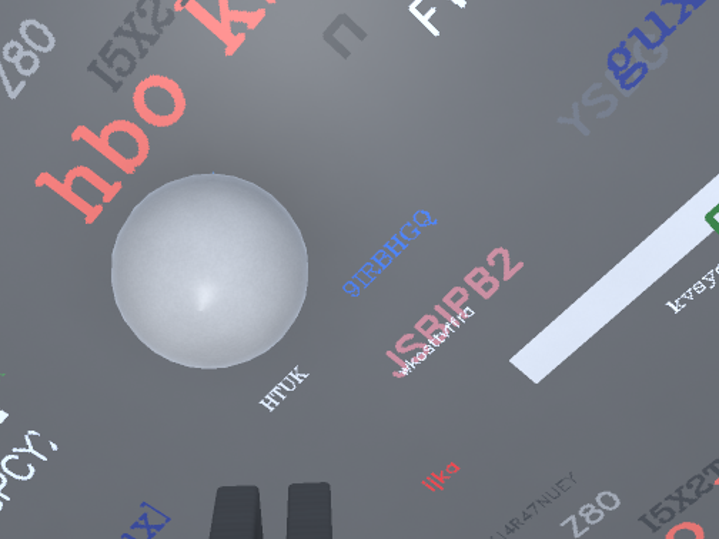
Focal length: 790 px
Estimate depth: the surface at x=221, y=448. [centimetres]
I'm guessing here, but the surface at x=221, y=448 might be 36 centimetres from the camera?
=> 29.2
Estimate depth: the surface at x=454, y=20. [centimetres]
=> 23.5
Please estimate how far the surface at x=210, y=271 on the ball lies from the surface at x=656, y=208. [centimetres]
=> 14.9
